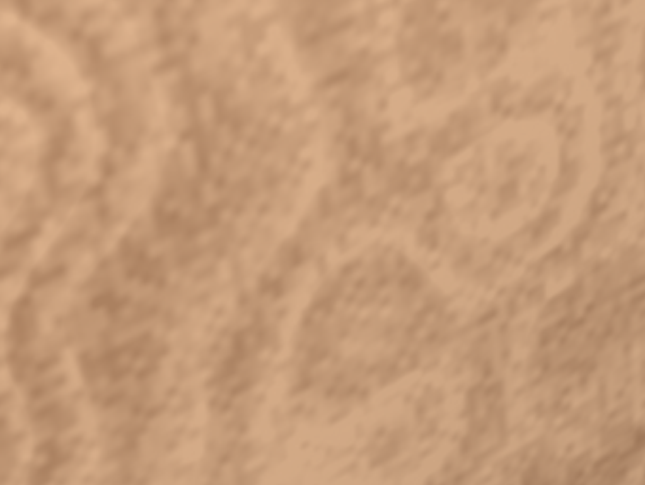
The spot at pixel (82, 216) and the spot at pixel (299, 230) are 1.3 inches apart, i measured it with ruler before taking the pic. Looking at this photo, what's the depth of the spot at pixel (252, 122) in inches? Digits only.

9.8

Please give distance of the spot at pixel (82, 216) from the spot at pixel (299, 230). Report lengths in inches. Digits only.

1.3

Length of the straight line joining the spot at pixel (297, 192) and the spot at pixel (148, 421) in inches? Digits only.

1.4

